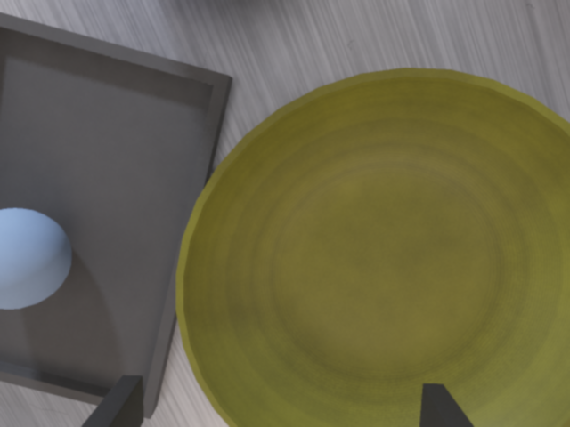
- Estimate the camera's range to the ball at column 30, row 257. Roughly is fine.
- 6 in
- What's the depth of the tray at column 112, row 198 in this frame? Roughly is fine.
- 7 in
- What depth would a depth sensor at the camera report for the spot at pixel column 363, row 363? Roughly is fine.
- 8 in
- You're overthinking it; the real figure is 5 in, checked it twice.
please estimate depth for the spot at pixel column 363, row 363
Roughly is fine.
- 5 in
